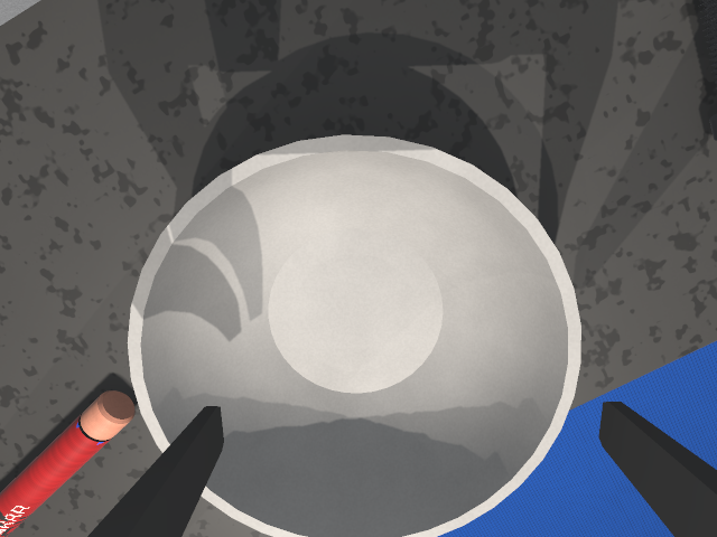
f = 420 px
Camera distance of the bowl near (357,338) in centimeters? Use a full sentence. Measured from the camera, the bowl near (357,338) is 13.5cm away.
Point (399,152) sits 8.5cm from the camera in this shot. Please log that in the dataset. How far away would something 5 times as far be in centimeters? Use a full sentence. It works out to 42.5cm.
